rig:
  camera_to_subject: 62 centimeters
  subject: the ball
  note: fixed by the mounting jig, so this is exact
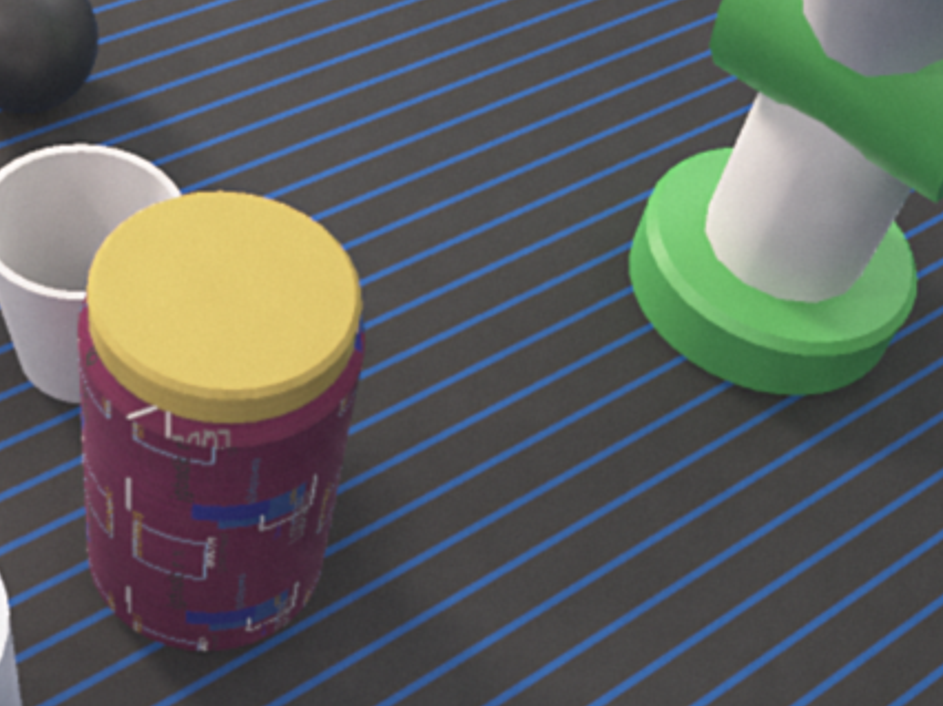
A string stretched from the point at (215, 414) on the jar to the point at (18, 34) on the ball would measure 28.2 centimeters.
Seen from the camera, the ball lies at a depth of 62 centimeters.
